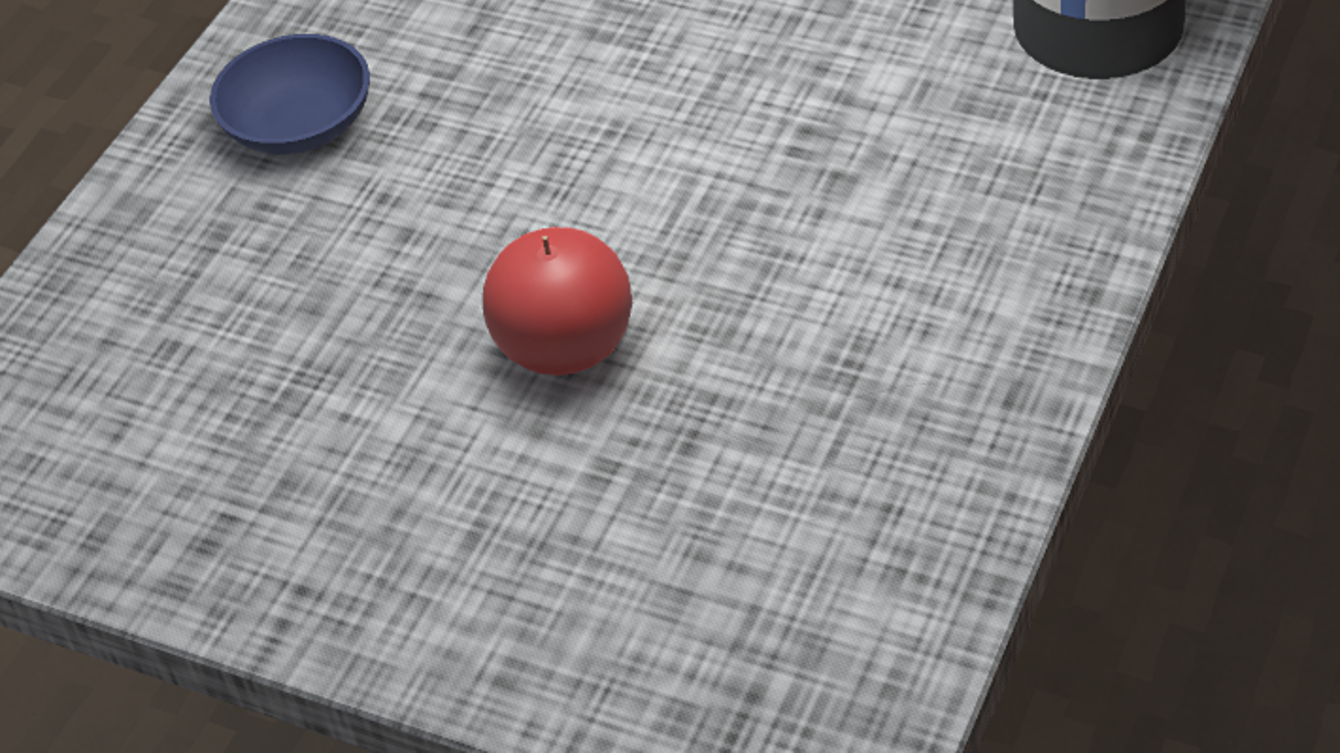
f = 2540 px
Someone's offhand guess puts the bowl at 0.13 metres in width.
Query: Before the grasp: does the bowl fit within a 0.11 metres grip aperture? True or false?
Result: true
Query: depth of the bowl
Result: 1.32 metres
